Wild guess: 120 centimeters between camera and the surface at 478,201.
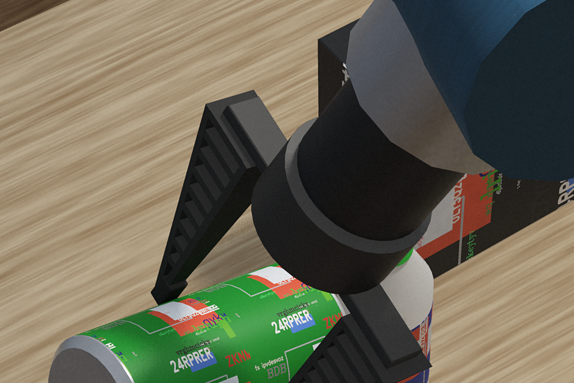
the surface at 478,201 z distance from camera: 136.3 centimeters
